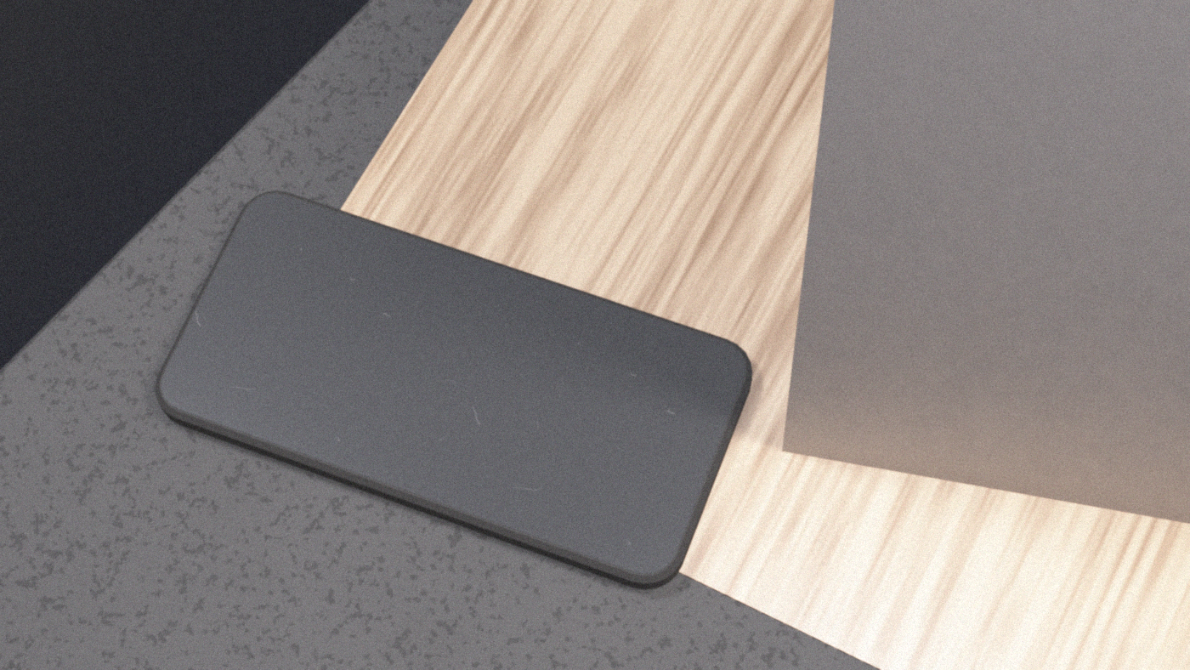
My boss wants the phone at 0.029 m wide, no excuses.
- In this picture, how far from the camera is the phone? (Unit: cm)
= 57.4
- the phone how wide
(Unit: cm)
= 7.1
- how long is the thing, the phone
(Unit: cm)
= 14.7
